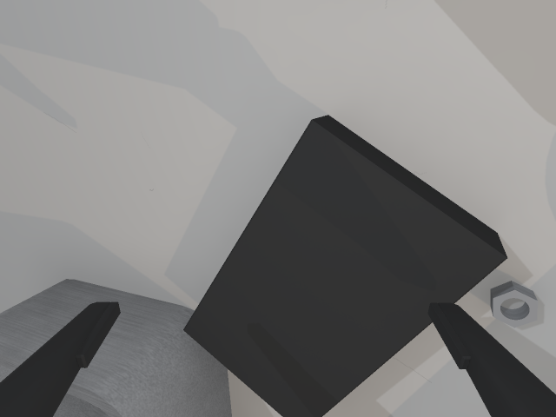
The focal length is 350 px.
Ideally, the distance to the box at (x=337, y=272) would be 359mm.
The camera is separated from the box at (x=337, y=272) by 126mm.
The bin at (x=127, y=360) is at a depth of 157mm.
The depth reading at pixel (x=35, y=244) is 234mm.
